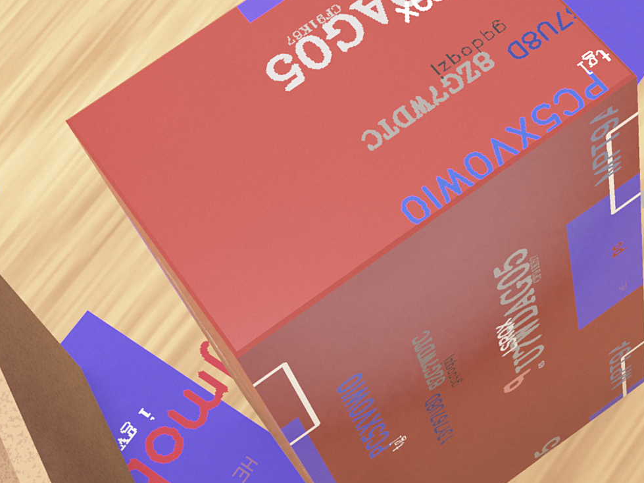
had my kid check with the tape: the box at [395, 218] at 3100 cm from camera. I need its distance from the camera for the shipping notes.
I think there's been a mix-up: it looks like 30.1 cm, not 3100 cm.
